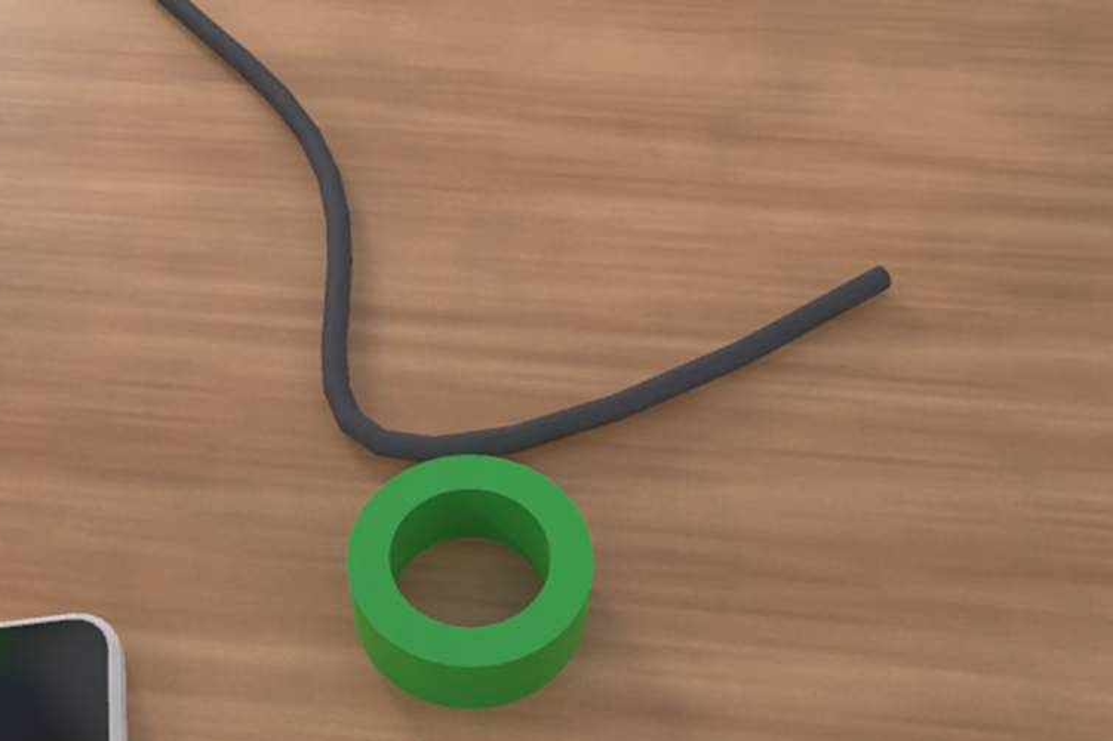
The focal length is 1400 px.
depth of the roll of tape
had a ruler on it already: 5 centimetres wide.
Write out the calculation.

Physical size: about 5.0 cm (from the question)
Edges: (349, 582), (590, 582)
Size in the image = 590 - 349 = 241 px
Distance from the camera = focal length * physical size / size in the image = 1400 * 5.0 / 241 = 29.0 cm
